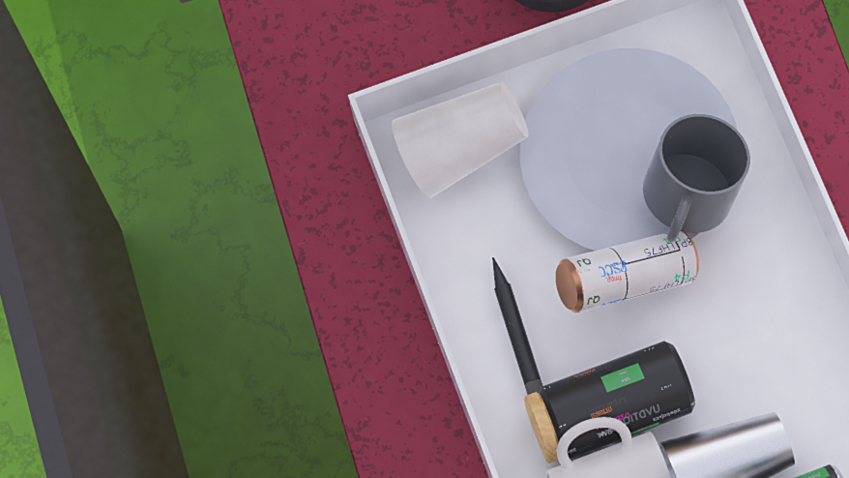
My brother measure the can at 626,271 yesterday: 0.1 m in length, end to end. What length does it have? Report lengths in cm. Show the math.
Real size ≈ 10.0 cm (your figure)
There's nothing to calculate: the length is 10.0 cm.
